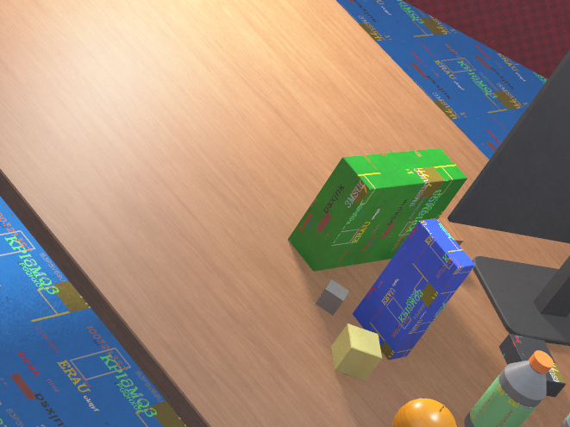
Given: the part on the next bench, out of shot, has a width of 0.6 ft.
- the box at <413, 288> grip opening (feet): 0.3
